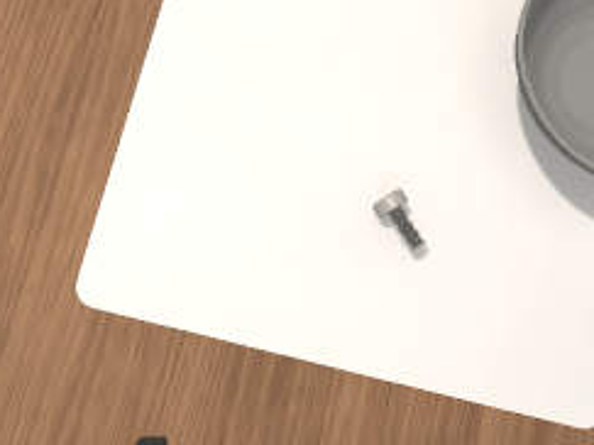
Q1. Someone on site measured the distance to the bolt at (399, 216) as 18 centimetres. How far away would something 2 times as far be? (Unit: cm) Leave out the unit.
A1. 36

